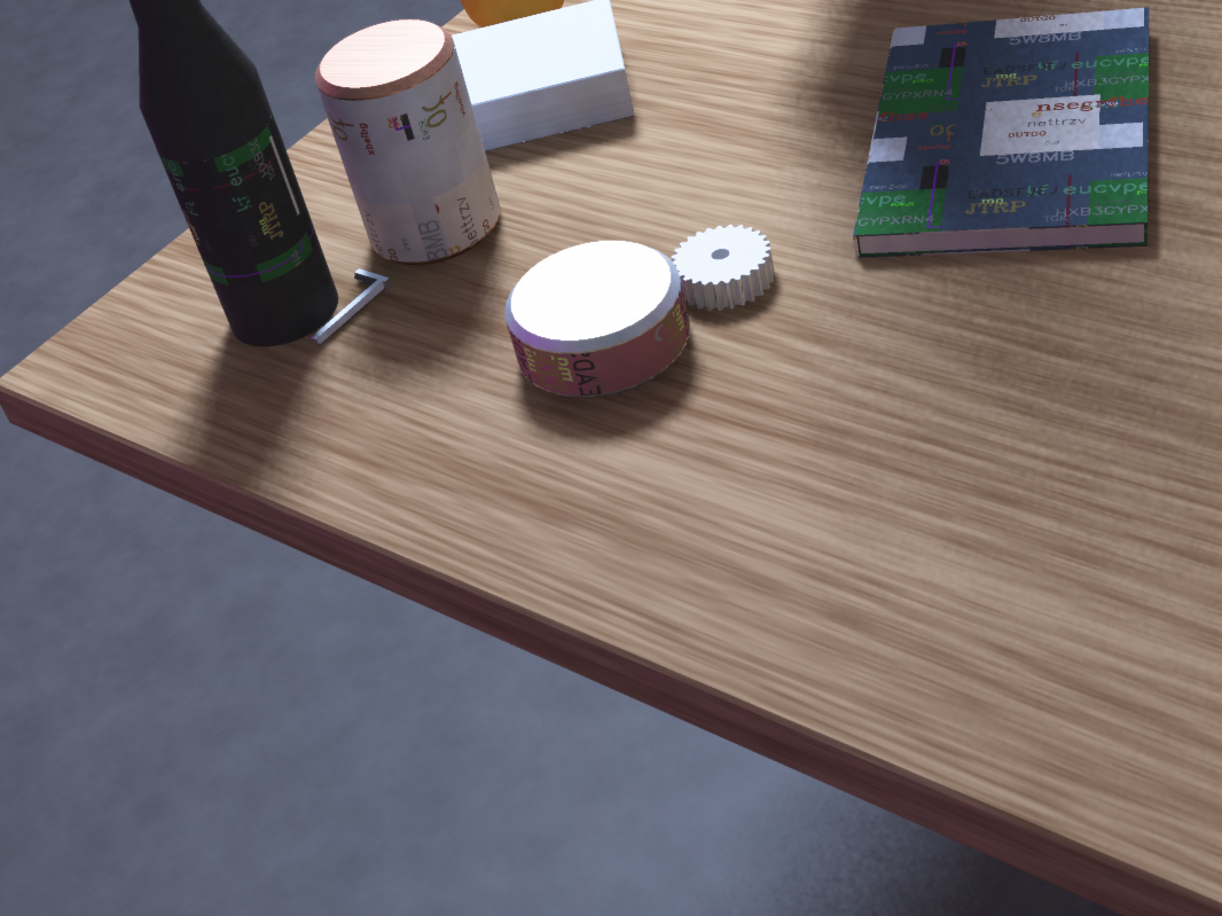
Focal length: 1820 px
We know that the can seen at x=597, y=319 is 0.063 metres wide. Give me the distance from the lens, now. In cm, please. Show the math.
Actual size = 6.3 cm (as stated)
Edge pixels: (512, 340), (683, 298)
Apparent size = √((683 − 512)² + (340 − 298)²) = 176 px
Depth = focal length × actual size ÷ apparent size = 1820 × 6.3 ÷ 176 = 65.1 cm
